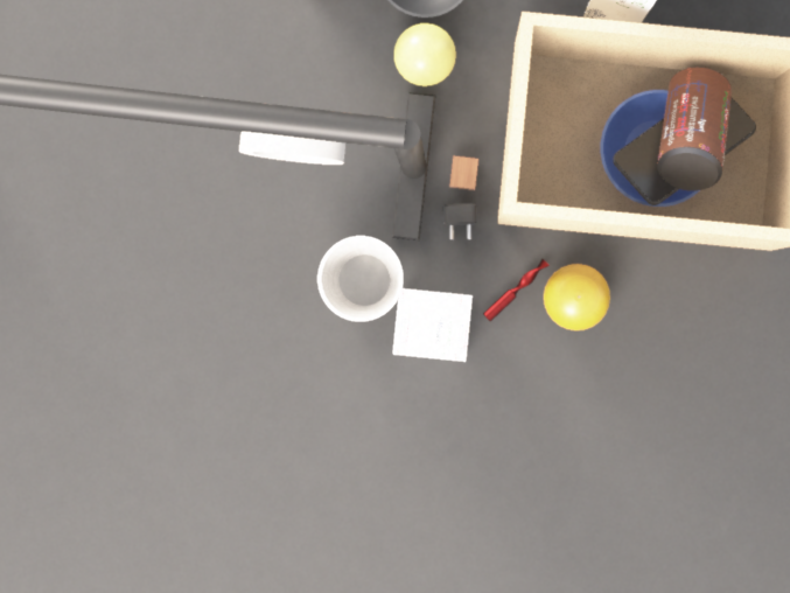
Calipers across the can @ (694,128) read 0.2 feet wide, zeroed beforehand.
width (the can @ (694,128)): 0.2 feet
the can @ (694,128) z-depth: 6 feet
